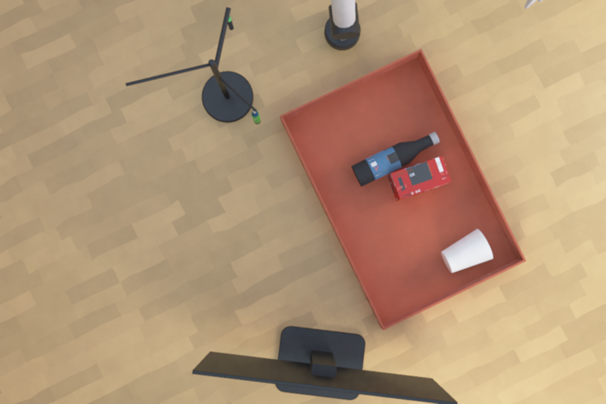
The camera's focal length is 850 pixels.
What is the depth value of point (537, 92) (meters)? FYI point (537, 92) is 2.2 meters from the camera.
2.2 meters

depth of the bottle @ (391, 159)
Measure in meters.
2.12 meters

